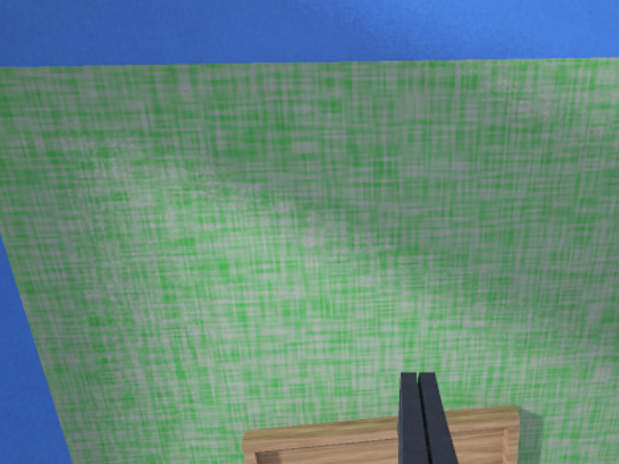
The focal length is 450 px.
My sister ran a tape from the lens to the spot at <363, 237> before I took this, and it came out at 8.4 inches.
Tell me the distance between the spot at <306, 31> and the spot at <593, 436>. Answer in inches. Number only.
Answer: 10.7
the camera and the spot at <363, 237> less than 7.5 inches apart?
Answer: no
